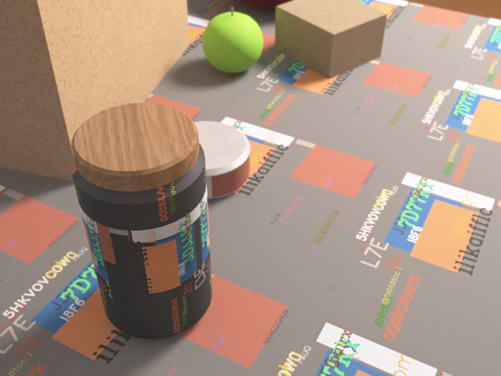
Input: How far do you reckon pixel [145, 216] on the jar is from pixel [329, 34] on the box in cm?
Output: about 42 centimeters
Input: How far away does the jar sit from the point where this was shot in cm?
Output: about 35 centimeters
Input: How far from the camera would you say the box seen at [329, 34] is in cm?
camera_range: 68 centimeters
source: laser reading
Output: 68 centimeters
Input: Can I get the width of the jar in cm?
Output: about 8 centimeters
